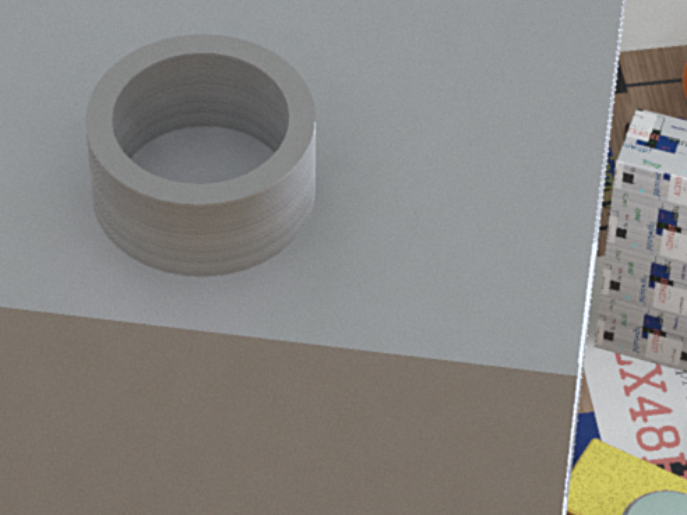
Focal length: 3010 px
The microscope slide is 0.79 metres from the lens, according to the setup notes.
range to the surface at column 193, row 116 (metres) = 1.35
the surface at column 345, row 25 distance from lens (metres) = 1.39
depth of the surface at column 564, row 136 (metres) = 1.35
